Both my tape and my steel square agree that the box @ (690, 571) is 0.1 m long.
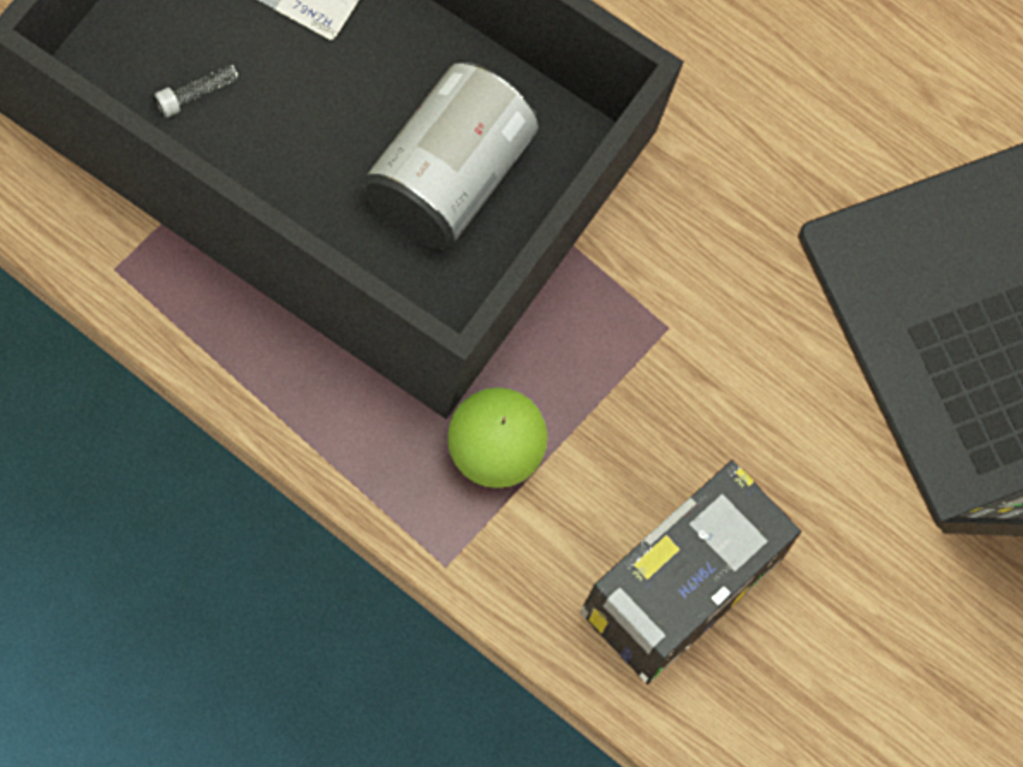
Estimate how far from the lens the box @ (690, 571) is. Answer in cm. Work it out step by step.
Physical size: about 10.0 cm (from the question)
Edges: (610, 644), (768, 498)
Apparent size = sqrt((768 - 610)^2 + (644 - 498)^2) = 215 px
Focal length: about 3440 px
Depth = focal length * physical size / apparent size = 3440 * 10.0 / 215 = 160.0 cm
